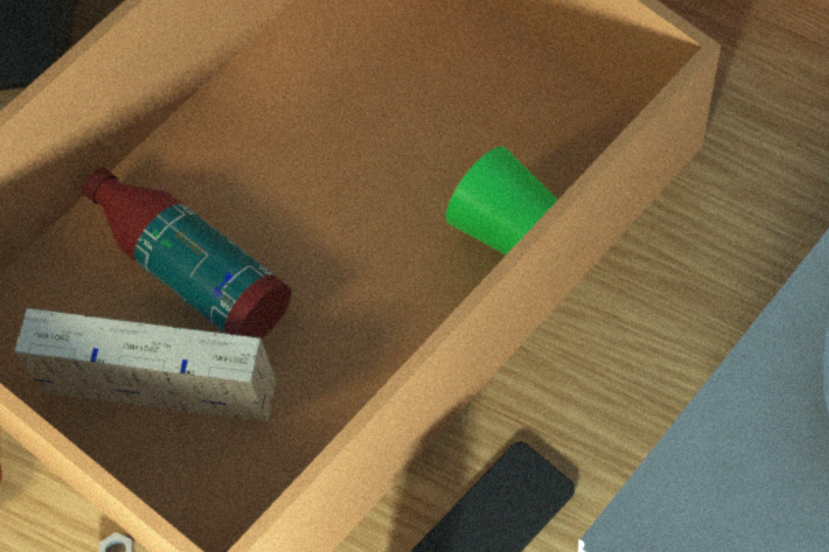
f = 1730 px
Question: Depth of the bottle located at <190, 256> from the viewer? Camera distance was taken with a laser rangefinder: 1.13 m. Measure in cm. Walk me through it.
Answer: Distance = 113.0 cm (your figure)
So the depth is 113.0 cm.
